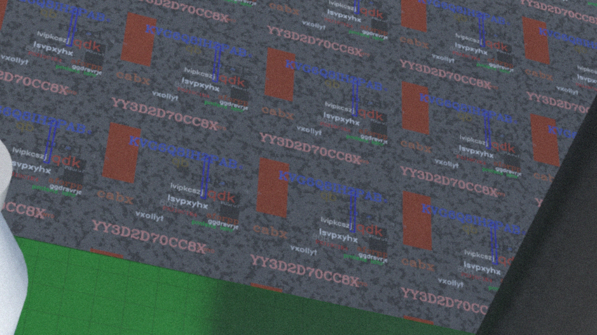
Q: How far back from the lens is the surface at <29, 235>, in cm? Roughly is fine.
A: The surface at <29, 235> sits about 152 cm away.
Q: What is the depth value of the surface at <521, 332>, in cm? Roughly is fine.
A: That's 32 cm.
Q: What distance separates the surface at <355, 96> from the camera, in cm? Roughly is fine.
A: Approximately 179 cm.
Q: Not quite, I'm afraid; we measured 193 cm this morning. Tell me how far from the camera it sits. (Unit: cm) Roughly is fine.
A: The camera is 193 cm from the surface at <355, 96>.
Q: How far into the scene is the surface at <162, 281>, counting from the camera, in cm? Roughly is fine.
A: Depth: 68 cm.
